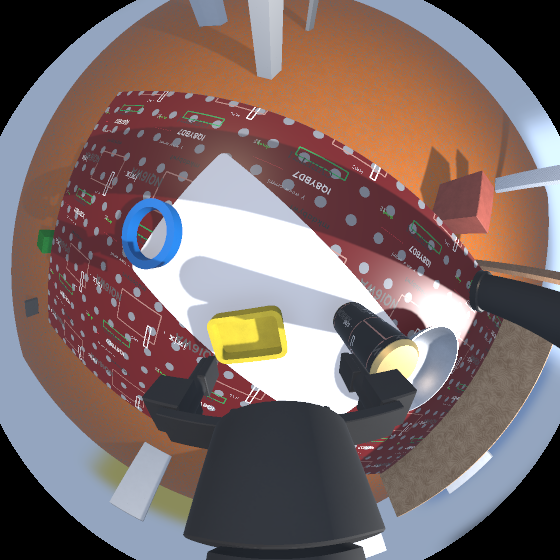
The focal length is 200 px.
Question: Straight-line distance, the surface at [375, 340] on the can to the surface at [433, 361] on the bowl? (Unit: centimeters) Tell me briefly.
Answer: Somewhere around 26.7 centimeters.

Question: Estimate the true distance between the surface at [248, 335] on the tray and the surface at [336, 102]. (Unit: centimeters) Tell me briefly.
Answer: About 151.9 centimeters apart.

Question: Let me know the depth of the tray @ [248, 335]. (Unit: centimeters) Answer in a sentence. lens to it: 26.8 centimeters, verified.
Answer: The stated value is 26.8 centimeters.

